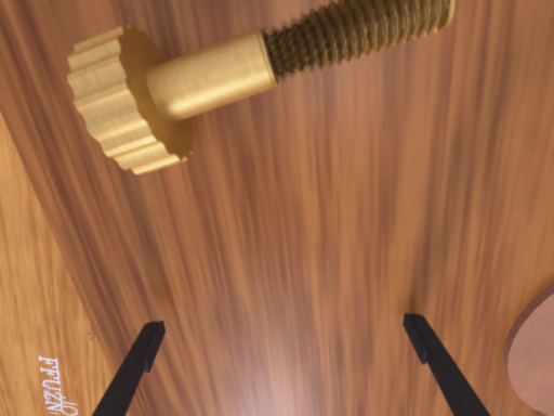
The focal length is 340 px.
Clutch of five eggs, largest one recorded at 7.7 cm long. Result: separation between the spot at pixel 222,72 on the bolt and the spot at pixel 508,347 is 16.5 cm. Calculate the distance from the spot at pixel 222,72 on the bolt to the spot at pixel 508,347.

It comes to 16.5 cm.

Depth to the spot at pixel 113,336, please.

Depth: 16 cm.

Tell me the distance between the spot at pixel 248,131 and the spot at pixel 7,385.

18.8 cm

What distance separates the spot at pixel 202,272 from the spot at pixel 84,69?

8.9 cm

